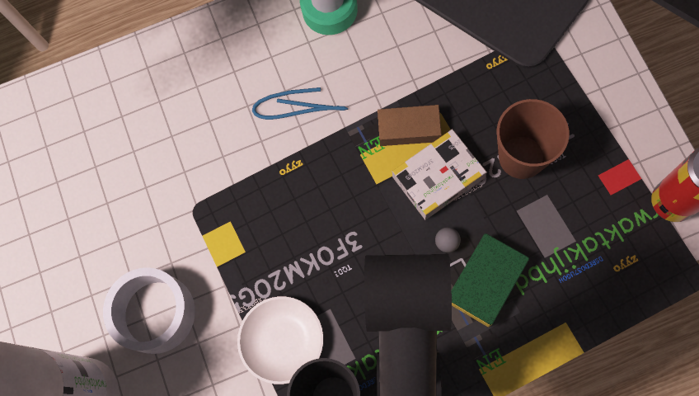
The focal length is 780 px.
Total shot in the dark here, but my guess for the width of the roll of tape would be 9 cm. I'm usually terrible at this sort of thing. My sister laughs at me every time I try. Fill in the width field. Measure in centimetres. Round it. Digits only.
10
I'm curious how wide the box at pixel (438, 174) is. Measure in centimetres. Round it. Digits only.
9
